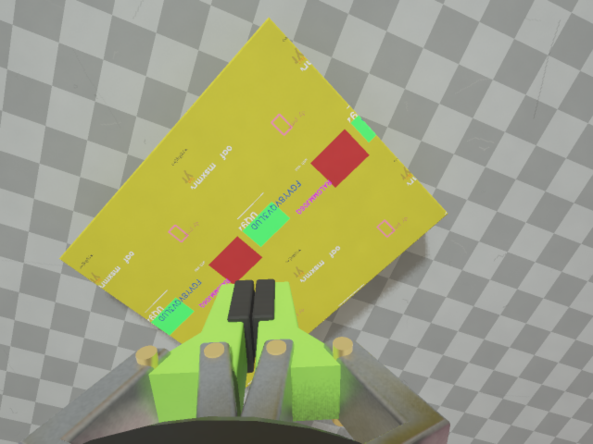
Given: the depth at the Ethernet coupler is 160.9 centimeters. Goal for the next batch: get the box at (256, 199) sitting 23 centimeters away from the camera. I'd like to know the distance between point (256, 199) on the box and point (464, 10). approximately 15.2 centimeters
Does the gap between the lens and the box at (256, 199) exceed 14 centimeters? yes
